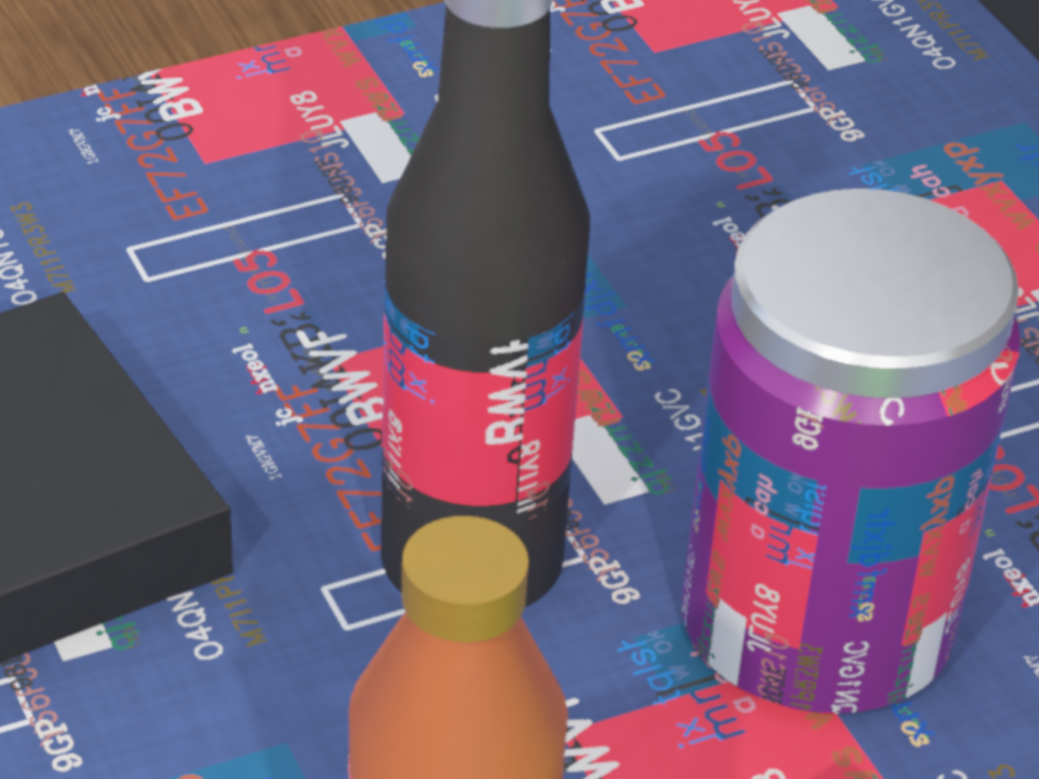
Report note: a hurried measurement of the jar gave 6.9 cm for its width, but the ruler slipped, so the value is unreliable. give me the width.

About 8.4 cm.

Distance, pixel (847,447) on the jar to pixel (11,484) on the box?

About 27.2 cm.

